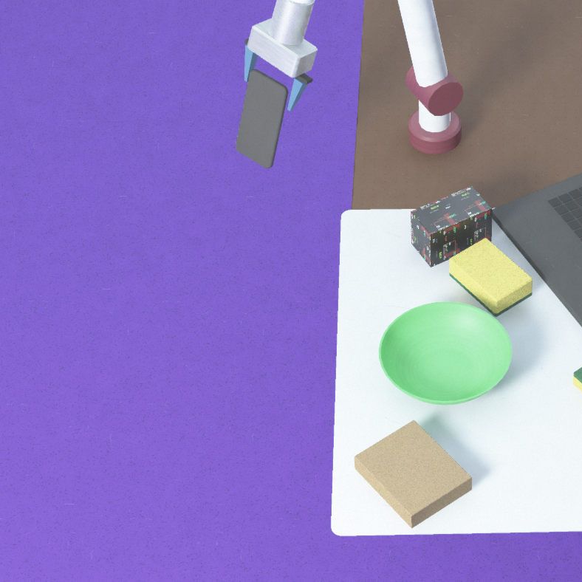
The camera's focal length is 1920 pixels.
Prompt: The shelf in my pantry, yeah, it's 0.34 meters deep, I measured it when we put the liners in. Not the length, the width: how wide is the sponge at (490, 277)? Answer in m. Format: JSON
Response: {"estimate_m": 0.08}

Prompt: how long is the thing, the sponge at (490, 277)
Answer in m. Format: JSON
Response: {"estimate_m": 0.12}

